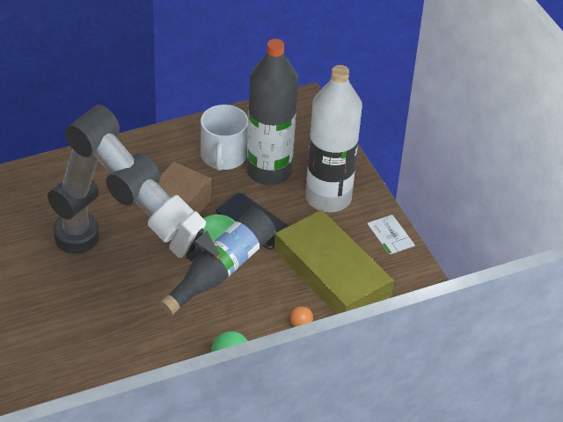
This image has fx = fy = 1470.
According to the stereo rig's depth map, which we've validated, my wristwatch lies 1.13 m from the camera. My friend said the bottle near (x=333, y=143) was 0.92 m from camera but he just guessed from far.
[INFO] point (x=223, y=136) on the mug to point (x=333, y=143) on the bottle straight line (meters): 0.24
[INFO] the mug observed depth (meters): 2.77
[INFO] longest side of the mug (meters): 0.13
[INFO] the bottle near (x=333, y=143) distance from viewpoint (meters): 2.63
